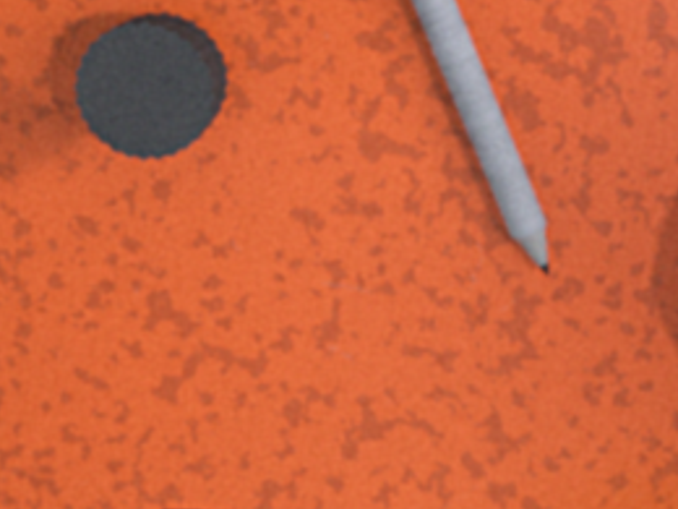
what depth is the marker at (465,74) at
31.8 centimetres
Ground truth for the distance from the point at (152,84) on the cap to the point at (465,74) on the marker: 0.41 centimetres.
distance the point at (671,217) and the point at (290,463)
14.3 centimetres
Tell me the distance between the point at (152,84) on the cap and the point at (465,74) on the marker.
It looks closer to 8.6 centimetres, so I'd double-check that 0.41 centimetres.
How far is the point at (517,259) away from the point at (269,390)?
8.9 centimetres
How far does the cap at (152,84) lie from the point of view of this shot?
31.6 centimetres
